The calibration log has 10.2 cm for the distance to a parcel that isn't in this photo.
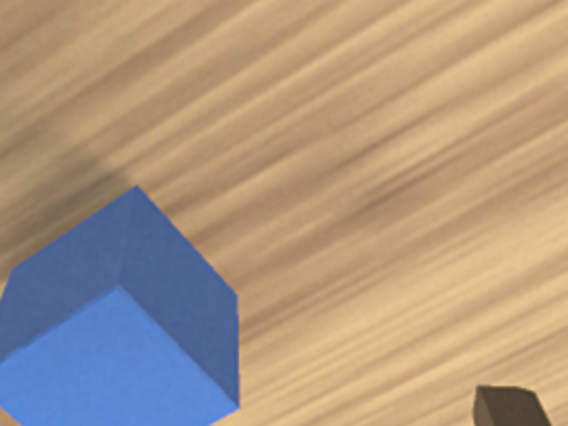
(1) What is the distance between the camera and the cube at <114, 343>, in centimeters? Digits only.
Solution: 12.9
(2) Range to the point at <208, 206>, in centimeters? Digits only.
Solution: 15.3
